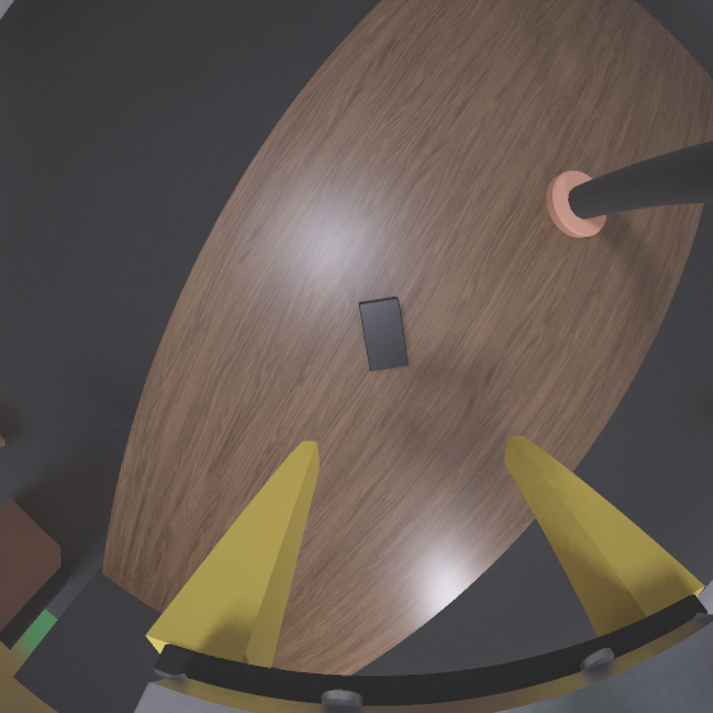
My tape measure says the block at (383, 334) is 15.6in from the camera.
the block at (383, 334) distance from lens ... 15.6in.
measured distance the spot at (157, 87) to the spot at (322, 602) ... 84in.
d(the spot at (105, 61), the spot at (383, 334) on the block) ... 92.8in.
